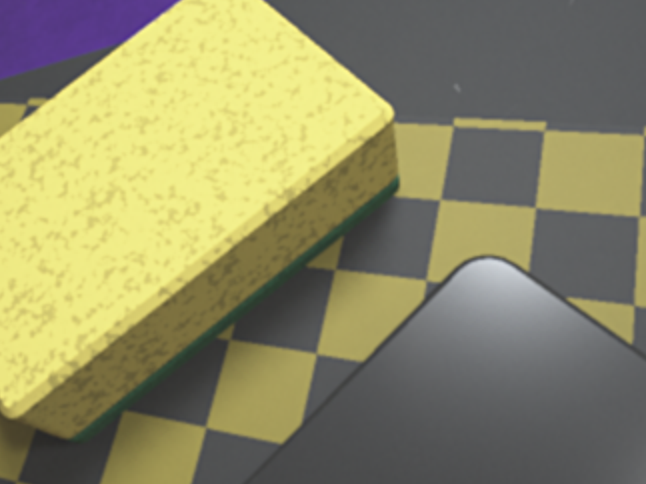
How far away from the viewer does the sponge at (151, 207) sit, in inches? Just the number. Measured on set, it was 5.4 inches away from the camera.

5.4

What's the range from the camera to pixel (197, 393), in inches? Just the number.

5.8

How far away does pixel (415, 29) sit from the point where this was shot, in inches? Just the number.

7.5

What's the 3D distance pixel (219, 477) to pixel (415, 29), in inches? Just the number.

5.1

